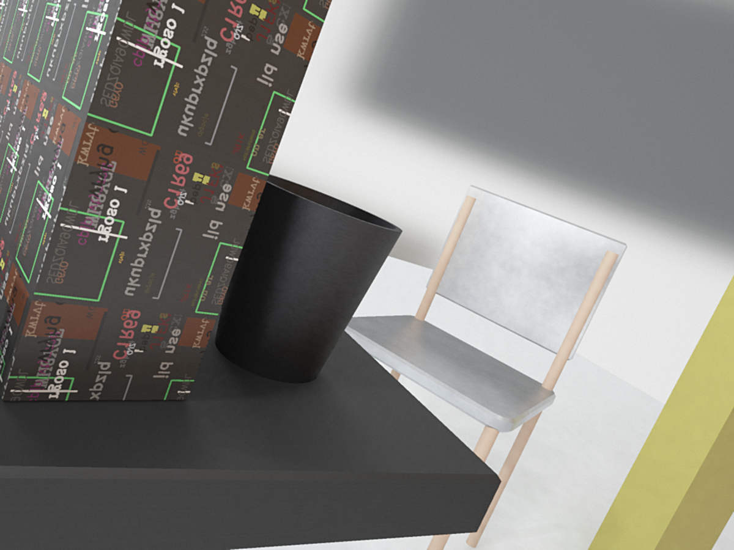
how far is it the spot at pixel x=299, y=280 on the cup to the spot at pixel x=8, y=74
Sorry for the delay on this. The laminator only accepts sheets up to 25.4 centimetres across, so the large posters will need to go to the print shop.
It's about 13.9 centimetres.
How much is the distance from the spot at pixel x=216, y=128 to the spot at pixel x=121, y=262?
About 4.8 centimetres.
